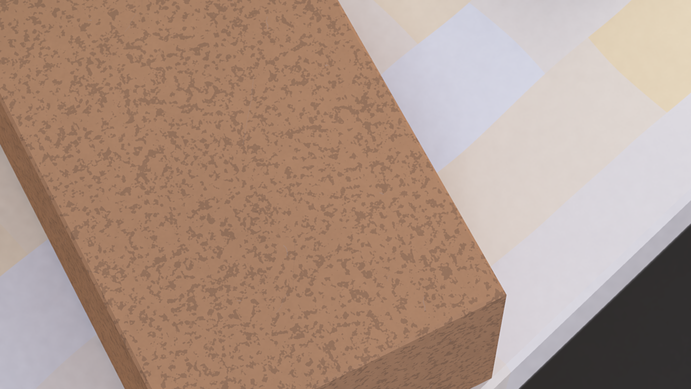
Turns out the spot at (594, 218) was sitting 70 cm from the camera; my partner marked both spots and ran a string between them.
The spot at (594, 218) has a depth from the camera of 70 cm.
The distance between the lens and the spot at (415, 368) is 64.1 cm.
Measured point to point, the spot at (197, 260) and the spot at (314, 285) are 2.8 cm apart.
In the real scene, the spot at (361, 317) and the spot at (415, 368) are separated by 2.7 cm, point to point.
